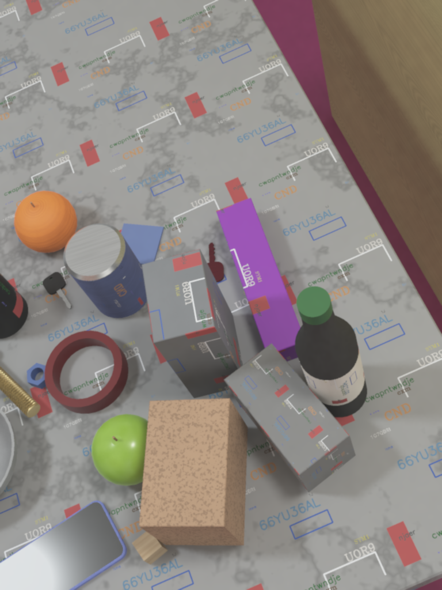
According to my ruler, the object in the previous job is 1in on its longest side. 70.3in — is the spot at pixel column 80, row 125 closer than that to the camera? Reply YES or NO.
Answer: YES.
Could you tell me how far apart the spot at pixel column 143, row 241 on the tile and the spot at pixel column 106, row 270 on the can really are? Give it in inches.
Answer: 5.7in or so.
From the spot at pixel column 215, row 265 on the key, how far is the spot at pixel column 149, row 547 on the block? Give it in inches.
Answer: Roughly 13.6in.
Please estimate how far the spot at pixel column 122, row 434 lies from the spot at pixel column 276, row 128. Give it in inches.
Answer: Looks like 18.2in.
